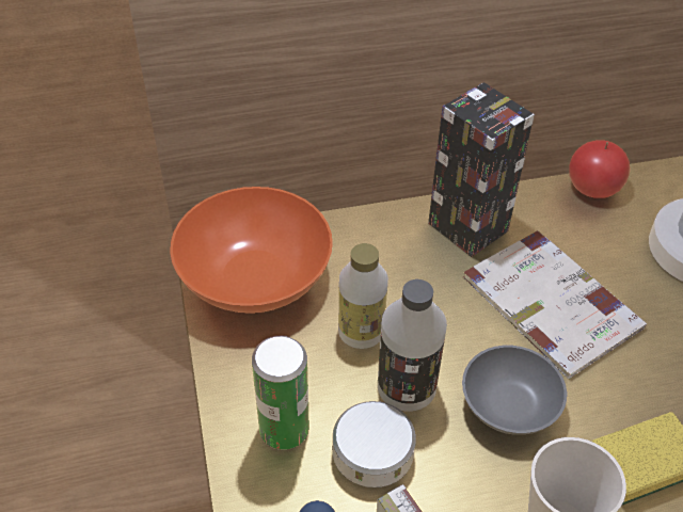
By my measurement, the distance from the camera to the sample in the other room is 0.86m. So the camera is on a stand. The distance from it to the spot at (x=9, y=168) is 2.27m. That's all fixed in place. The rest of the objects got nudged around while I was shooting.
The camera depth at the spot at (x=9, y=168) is 2.27m.
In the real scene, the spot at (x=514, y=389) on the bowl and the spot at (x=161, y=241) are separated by 1.31m, point to point.
